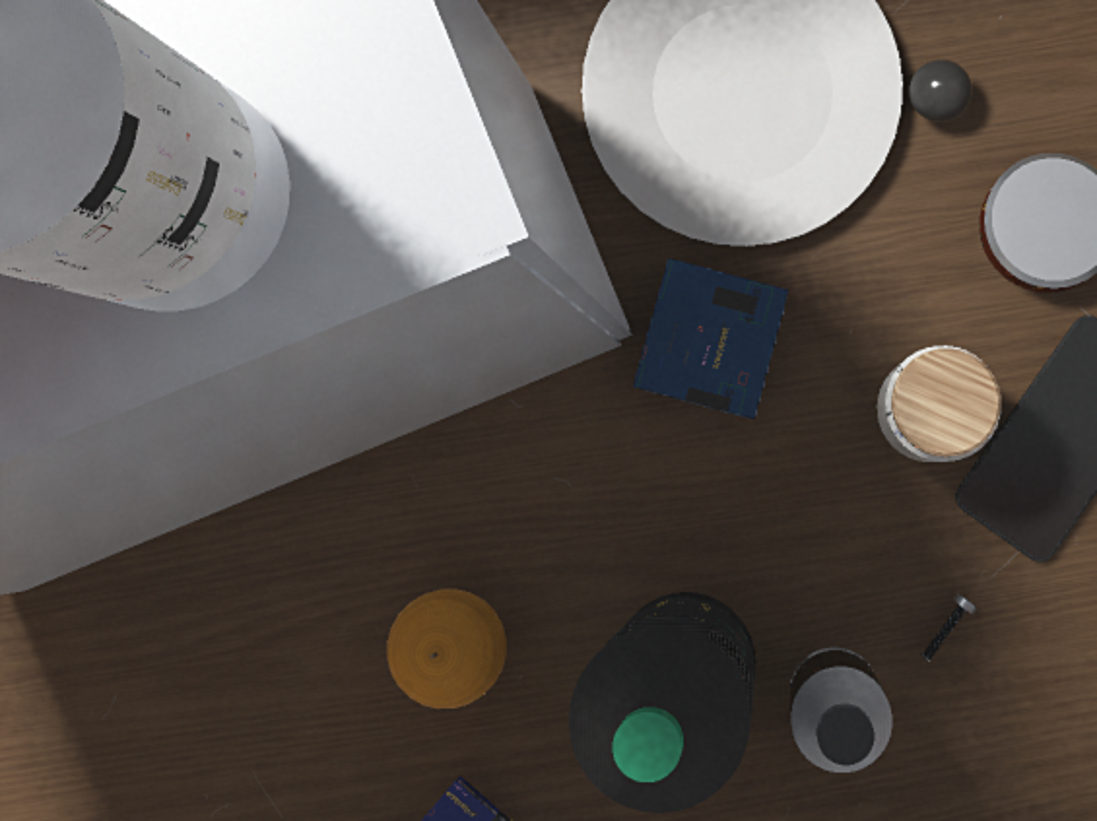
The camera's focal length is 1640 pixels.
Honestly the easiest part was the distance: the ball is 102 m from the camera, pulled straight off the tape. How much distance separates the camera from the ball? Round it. Roughly 102 cm. The 102 m figure must have the wrong number or unit.
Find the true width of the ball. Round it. Probably around 4 cm.
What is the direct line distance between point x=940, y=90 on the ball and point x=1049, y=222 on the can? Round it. Straight line: 11 cm.
